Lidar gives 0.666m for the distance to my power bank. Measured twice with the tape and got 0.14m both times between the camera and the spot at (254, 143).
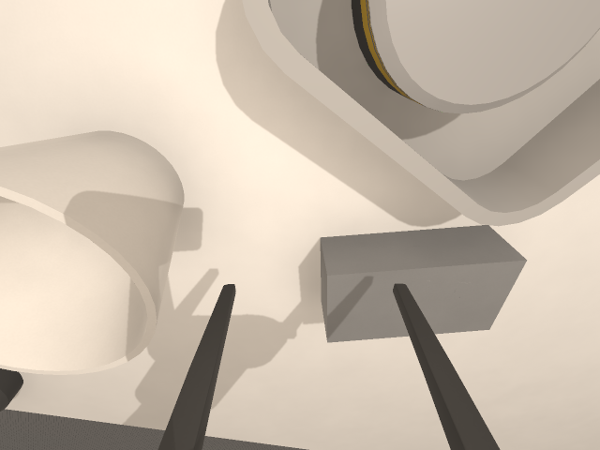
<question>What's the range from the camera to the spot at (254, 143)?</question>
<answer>0.14m.</answer>
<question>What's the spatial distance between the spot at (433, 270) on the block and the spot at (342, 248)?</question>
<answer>0.05m.</answer>
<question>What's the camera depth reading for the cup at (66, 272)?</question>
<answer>0.133m.</answer>
